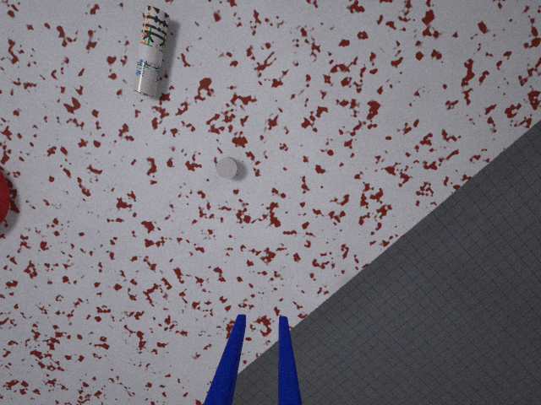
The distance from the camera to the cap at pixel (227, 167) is 23.7 cm.
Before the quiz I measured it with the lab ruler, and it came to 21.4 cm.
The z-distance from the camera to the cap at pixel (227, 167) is 21.4 cm.
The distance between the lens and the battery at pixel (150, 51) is 19.2 cm.
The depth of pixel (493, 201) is 108.5 cm.
